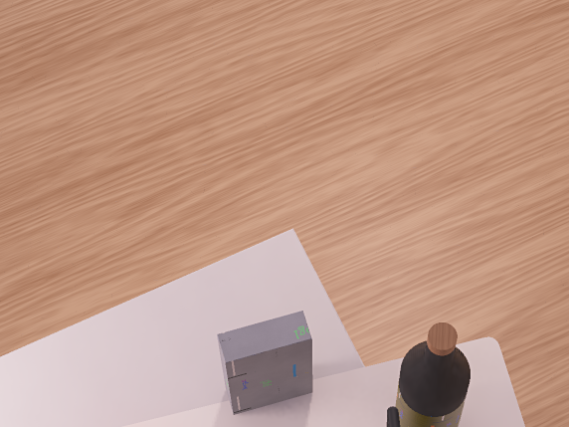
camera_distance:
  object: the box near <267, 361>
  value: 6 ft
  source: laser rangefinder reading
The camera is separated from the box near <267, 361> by 6 ft.
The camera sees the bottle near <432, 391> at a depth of 5.8 ft.
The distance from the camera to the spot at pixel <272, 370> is 6.1 ft.
